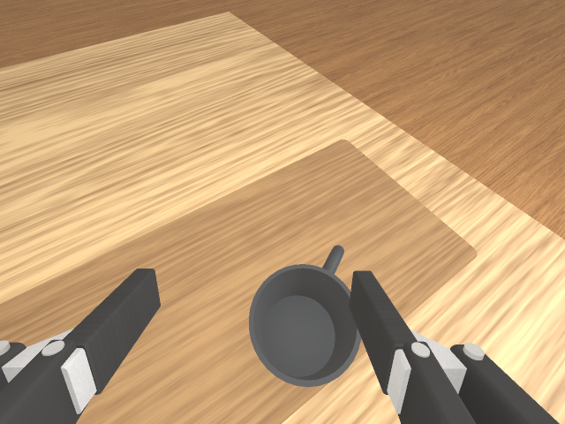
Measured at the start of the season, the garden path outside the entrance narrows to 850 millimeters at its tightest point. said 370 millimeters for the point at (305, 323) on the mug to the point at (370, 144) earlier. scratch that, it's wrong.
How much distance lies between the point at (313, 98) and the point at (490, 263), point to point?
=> 337 millimeters
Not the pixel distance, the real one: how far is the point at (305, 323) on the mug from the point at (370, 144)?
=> 262 millimeters
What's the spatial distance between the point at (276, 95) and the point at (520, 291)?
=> 410 millimeters
